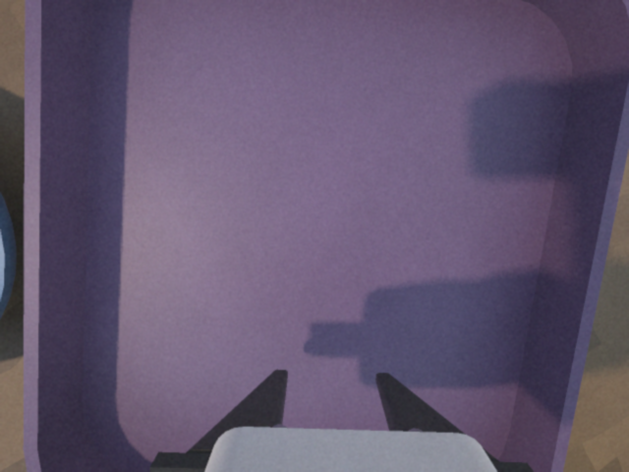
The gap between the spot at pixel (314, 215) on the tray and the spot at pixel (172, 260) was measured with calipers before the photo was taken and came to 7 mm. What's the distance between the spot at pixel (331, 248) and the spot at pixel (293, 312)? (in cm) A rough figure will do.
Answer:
4 cm
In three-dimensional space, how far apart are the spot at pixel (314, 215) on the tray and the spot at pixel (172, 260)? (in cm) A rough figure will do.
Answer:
About 7 cm, going by the photo. Is 7 mm a typo?
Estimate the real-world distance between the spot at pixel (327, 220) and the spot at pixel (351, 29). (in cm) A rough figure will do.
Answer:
8 cm
